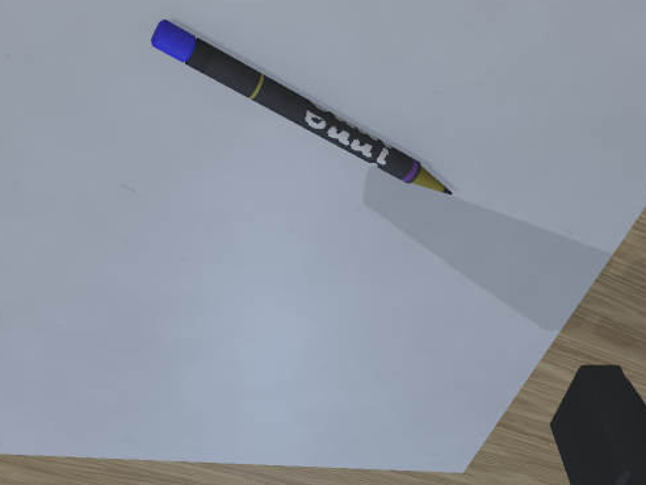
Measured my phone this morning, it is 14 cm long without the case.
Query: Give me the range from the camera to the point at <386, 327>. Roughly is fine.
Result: 30 cm
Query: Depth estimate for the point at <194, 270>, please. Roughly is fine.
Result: 26 cm
